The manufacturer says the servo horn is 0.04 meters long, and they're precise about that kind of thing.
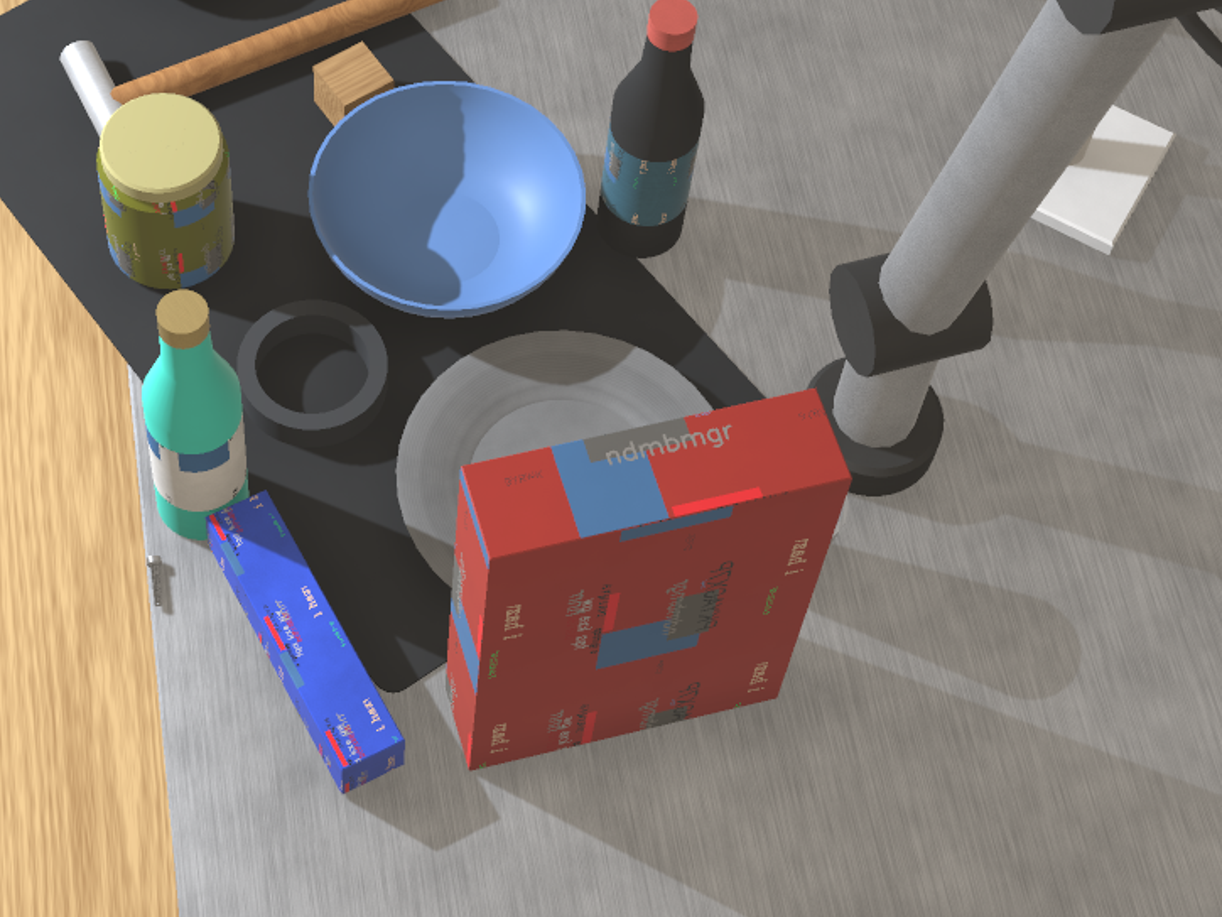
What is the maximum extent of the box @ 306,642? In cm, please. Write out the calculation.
Depth ≈ 157.0 cm
Edge pixels: (233, 506), (377, 775)
Apparent size = √((377 − 233)² + (775 − 506)²) = 305 px
Focal length ≈ 2550 px
Physical size = depth × apparent size / focal length = 157.0 × 305 / 2550 = 18.8 cm
